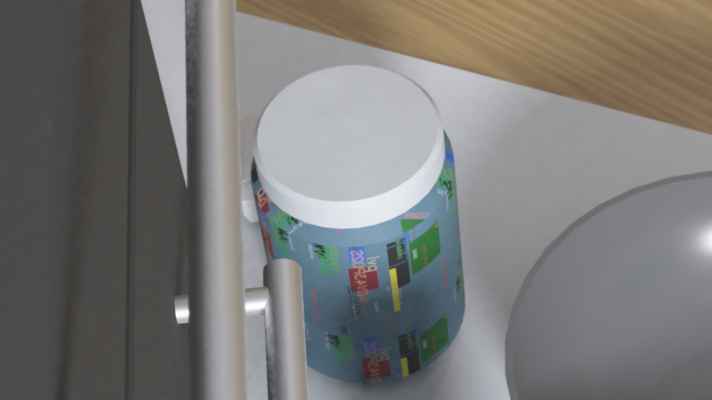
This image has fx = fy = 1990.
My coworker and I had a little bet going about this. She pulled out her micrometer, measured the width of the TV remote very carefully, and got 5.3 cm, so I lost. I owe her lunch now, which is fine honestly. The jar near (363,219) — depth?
about 71.5 cm
